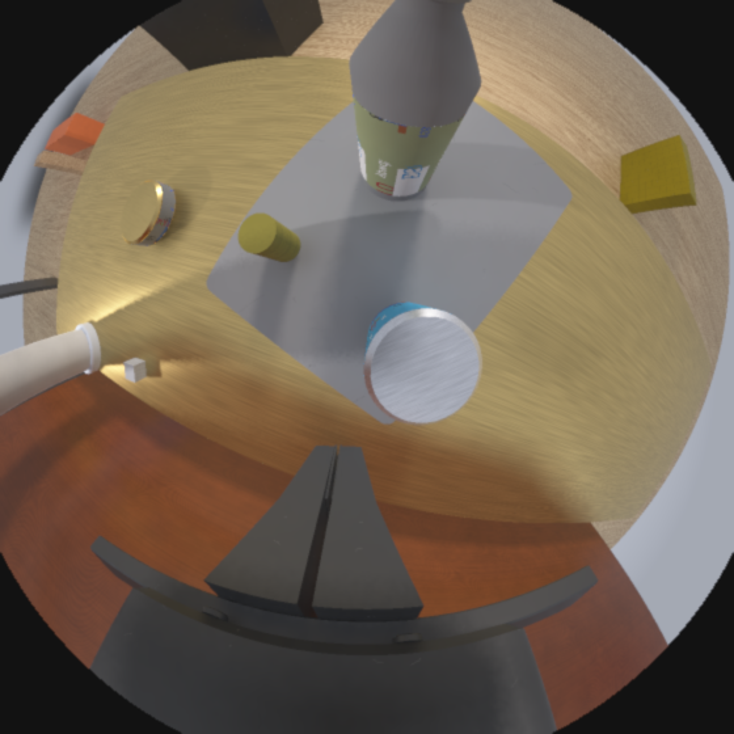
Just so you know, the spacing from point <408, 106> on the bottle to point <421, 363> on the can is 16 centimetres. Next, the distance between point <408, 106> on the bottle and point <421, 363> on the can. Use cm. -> 16 centimetres
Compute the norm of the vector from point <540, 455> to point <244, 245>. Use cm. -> ~49 centimetres
